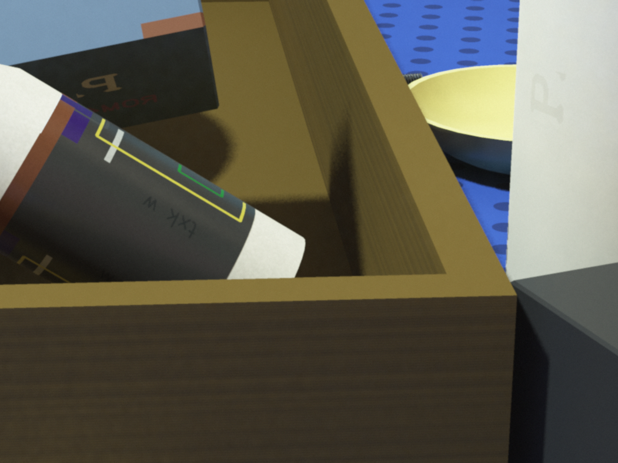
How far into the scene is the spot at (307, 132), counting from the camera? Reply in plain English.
It's roughly 76 centimeters from the lens.
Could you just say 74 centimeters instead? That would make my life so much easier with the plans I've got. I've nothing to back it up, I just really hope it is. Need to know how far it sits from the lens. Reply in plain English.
I'd estimate 76 centimeters.
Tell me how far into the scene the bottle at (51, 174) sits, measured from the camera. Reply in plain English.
It's about 43 centimeters away.
